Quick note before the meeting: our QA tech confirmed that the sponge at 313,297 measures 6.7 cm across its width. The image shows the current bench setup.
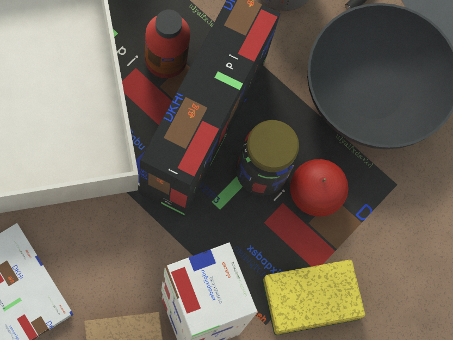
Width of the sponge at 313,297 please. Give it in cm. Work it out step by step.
Real span ≈ 6.7 cm (from the question)
No estimate is needed, so the answer is 6.7 cm.
